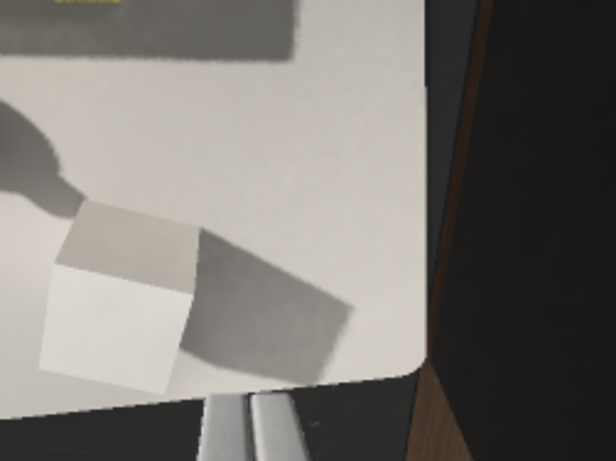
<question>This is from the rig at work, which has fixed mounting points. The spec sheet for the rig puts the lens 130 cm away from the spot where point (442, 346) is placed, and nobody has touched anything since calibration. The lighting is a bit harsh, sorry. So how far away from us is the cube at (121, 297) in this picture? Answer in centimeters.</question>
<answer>16.1 centimeters.</answer>
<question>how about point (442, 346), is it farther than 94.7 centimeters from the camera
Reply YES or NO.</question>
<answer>YES</answer>
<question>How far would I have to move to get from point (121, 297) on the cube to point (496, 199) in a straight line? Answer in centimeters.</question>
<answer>93.3 centimeters</answer>
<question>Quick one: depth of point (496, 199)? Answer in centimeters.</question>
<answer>102.7 centimeters.</answer>
